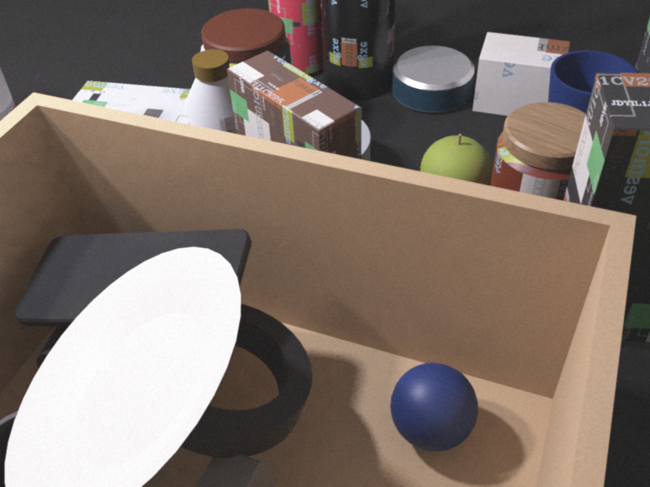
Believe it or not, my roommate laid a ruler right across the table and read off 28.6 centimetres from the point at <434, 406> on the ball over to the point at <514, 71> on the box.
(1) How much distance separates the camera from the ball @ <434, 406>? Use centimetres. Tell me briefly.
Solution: Depth: 32.2 centimetres.
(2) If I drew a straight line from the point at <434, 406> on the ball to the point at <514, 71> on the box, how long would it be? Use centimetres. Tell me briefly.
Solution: I get 28.6 centimetres.
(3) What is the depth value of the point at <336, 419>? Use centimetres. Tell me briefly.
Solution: Depth: 36.1 centimetres.
